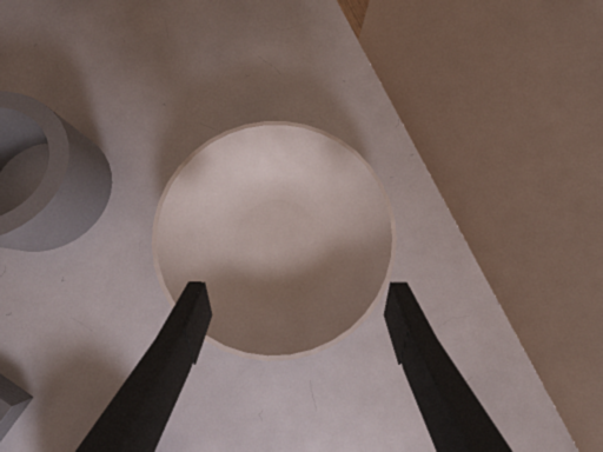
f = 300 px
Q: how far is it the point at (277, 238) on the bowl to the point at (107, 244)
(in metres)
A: ~0.128m
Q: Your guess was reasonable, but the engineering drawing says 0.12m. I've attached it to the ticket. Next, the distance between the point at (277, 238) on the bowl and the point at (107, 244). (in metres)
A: 0.12m
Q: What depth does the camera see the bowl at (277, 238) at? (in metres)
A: ~0.215m
